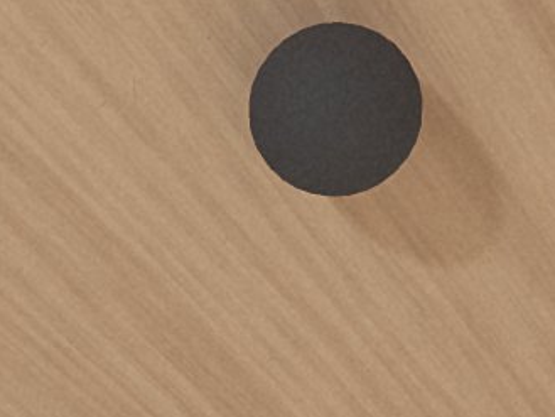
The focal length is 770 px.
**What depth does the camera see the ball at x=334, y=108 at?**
6.8 inches

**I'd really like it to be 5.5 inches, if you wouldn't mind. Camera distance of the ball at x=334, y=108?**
6.8 inches

